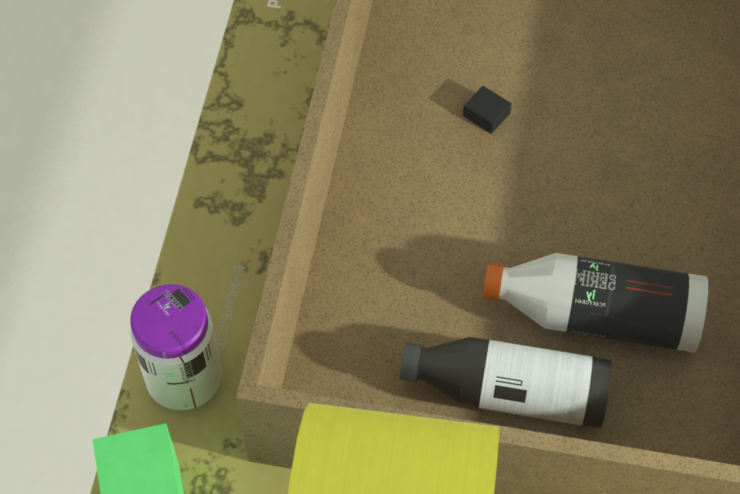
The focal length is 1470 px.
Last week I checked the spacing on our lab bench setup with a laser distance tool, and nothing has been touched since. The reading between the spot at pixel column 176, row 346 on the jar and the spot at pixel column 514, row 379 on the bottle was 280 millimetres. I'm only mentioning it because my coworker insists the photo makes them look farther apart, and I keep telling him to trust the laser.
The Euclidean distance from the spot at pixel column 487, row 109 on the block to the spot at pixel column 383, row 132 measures 101 millimetres.
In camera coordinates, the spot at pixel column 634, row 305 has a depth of 1248 millimetres.
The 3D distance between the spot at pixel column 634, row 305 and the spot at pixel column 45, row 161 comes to 1262 millimetres.
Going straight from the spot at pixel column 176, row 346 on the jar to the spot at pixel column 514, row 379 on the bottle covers 280 millimetres.
